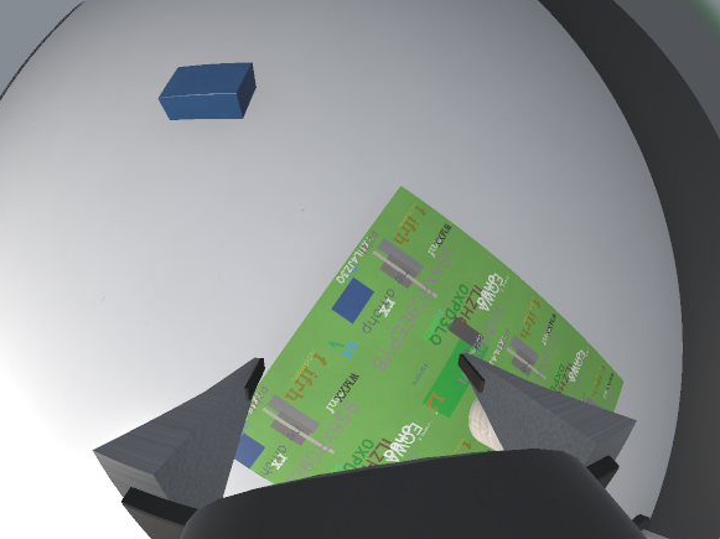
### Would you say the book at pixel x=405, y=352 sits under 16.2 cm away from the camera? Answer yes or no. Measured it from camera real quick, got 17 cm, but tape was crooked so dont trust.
Yes.

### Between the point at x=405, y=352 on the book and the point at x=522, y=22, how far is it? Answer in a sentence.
The distance from the point at x=405, y=352 on the book to the point at x=522, y=22 is 53.8 cm.

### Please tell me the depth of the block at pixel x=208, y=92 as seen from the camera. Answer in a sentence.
The z-distance from the camera to the block at pixel x=208, y=92 is 13.5 cm.

